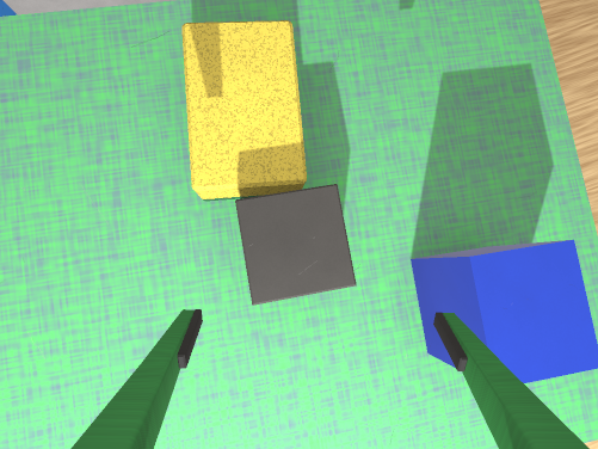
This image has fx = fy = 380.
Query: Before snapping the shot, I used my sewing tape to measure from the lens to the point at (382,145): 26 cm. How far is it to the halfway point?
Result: 13 cm
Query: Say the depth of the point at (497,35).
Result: 27.8 cm
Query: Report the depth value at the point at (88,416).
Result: 22.3 cm
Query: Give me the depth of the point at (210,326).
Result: 23.6 cm
